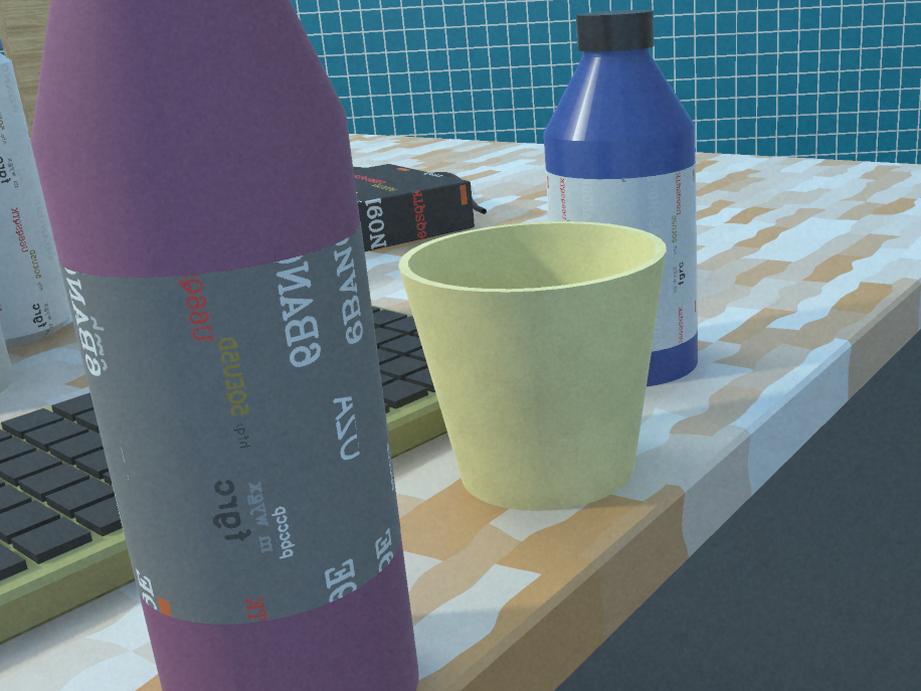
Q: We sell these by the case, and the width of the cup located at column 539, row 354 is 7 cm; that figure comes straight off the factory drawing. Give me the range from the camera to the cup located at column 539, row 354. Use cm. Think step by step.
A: Actual span ≈ 7.0 cm, as given
Edge pixels: (428, 366), (649, 366)
Apparent span = 649 − 428 = 221 px
Focal length ≈ 1080 px
Distance = focal length × actual span / apparent span = 1080 × 7.0 / 221 = 34.2 cm
